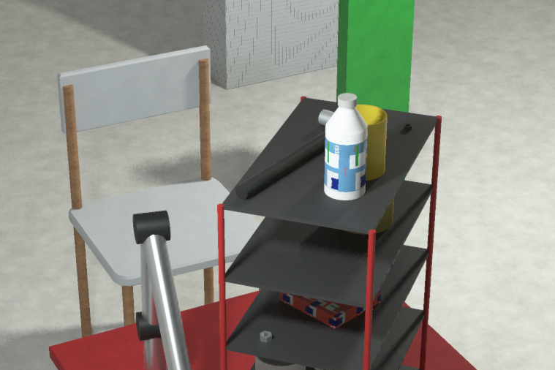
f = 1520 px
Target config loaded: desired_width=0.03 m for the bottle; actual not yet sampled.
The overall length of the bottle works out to 0.18 m.
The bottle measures 0.07 m across.
